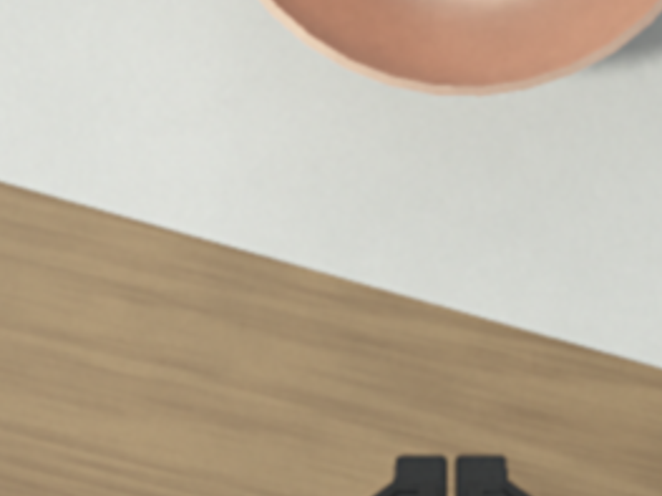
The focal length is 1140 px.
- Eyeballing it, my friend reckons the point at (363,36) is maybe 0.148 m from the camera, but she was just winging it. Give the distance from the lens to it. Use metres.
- 0.391 m
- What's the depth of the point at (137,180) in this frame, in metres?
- 0.446 m
